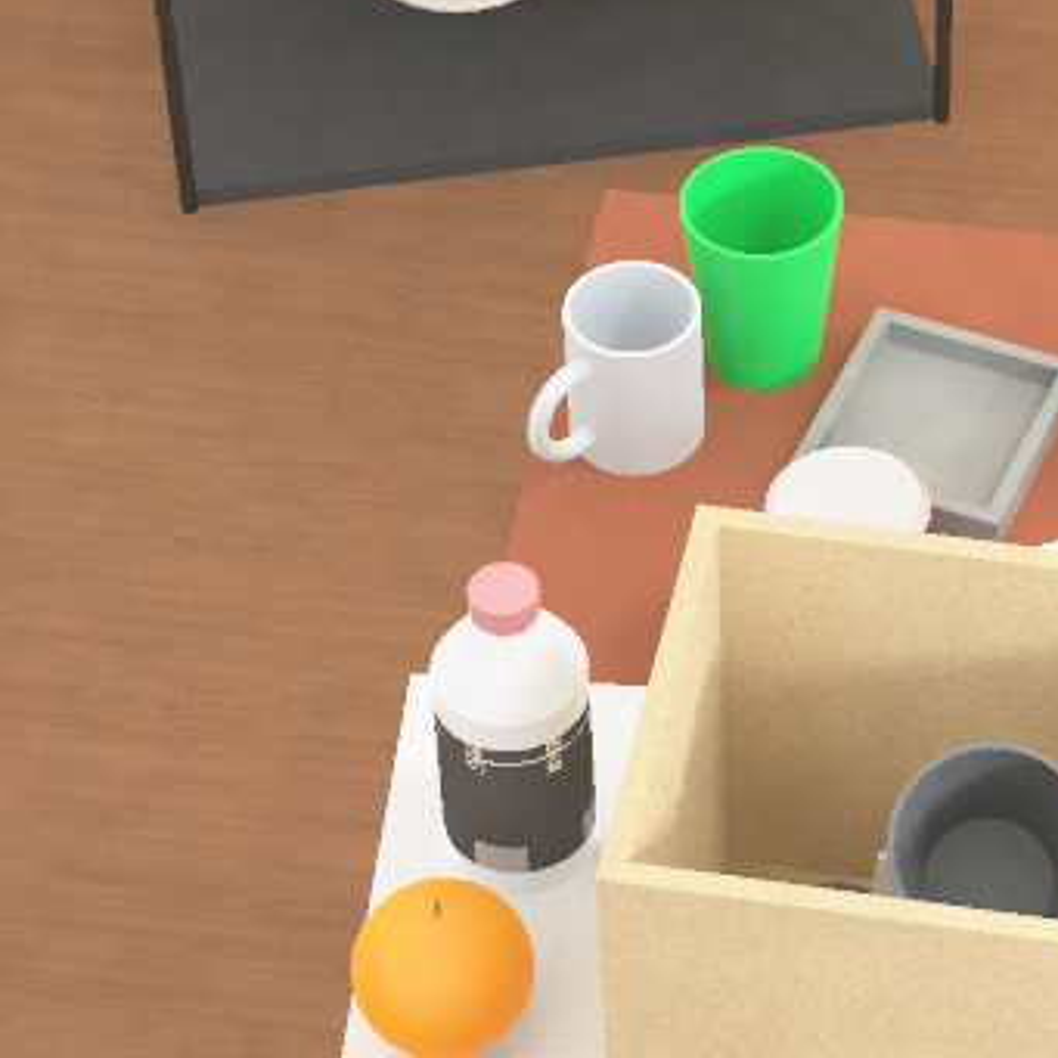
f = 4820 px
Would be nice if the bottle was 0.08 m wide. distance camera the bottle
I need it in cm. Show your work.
Physical size ≈ 6.8 cm
Edge pixels: (434, 732), (592, 722)
Apparent size = √((592 - 434)² + (732 - 722)²) = 158 px
Distance = focal length × physical size / apparent size = 4820 × 6.8 / 158 = 207.4 cm
